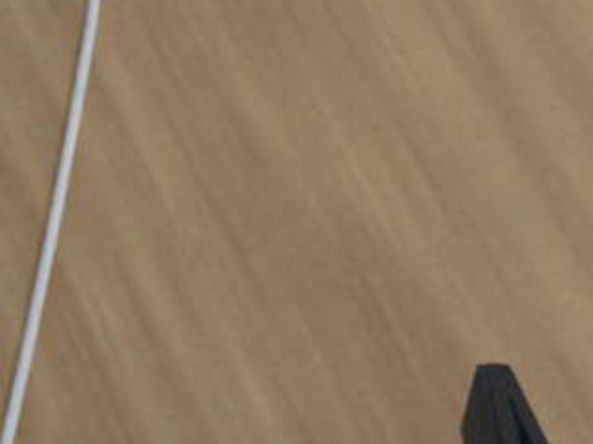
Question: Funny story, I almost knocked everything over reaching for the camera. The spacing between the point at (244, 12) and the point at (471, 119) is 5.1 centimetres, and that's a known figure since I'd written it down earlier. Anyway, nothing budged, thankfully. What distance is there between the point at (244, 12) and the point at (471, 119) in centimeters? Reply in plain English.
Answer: The 3D distance between the point at (244, 12) and the point at (471, 119) comes to 5.1 centimetres.

